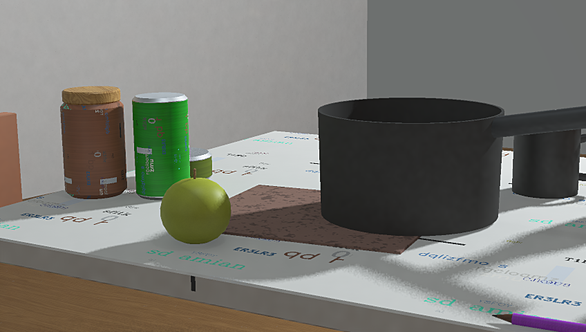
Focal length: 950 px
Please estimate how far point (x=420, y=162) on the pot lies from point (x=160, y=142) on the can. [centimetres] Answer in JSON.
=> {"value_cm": 33.3}
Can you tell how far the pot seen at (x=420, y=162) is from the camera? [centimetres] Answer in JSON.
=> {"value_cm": 93.4}
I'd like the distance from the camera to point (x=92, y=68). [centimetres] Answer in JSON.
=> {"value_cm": 459.3}
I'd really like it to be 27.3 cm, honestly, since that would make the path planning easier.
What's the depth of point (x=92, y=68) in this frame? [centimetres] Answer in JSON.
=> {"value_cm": 459.3}
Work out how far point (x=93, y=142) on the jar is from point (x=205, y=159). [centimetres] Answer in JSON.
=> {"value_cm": 16.1}
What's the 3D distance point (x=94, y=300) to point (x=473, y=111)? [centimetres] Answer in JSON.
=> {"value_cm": 214.6}
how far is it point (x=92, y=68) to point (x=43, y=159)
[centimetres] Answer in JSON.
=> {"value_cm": 50.9}
